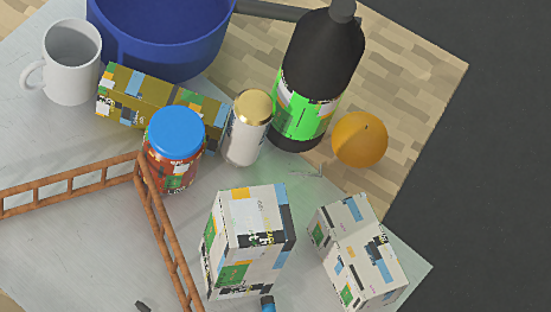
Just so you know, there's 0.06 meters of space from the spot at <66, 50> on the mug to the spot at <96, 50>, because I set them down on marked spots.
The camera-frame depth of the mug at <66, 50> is 1.63 meters.
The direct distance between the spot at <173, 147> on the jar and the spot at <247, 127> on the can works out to 0.09 meters.
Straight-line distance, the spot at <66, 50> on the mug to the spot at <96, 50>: 0.06 meters.
